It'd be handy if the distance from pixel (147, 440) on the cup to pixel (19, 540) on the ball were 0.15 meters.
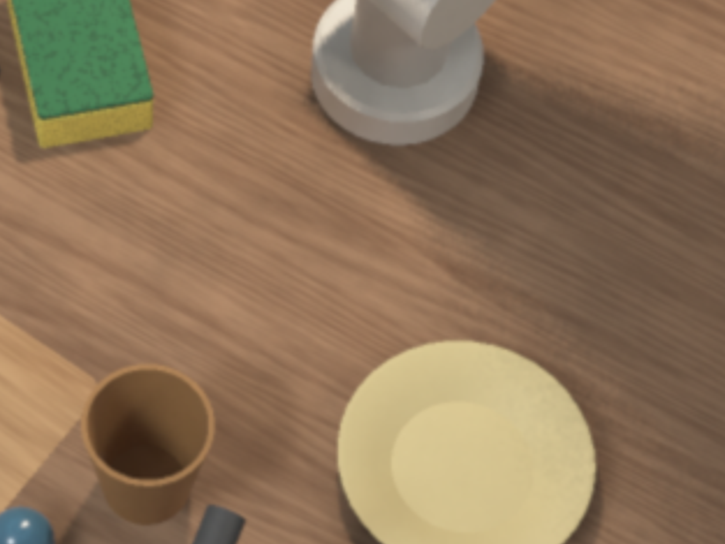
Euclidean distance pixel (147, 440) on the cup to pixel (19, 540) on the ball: 0.11 meters
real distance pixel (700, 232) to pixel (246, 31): 0.31 meters
